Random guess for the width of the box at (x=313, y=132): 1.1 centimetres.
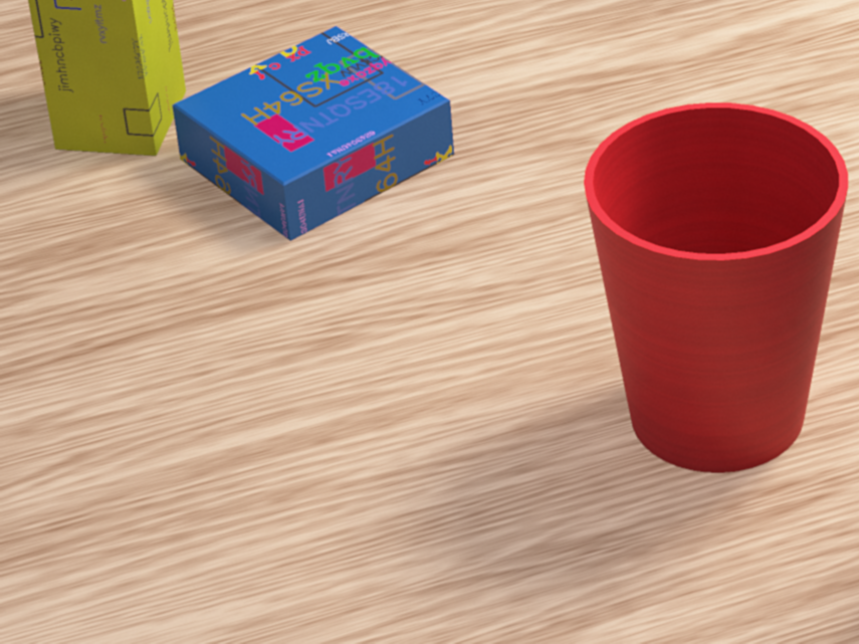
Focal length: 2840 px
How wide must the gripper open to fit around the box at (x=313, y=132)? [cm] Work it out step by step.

Distance ≈ 110.6 cm
Opposite edges: (212, 182), (417, 79)
Span in the image = sqrt((417 - 212)^2 + (182 - 79)^2) = 229 px
Actual span = distance * span in the image / focal length = 110.6 * 229 / 2840 = 8.9 cm
